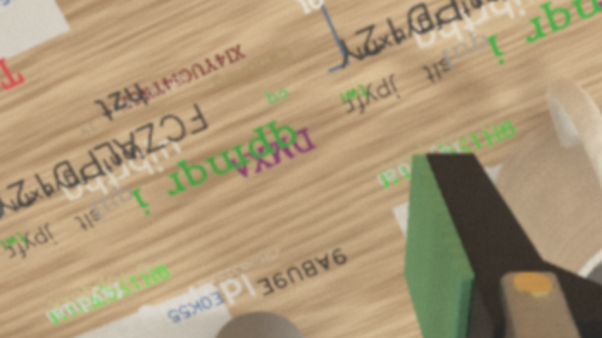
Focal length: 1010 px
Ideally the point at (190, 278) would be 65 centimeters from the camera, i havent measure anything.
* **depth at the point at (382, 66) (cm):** 41.6
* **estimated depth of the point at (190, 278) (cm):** 45.4
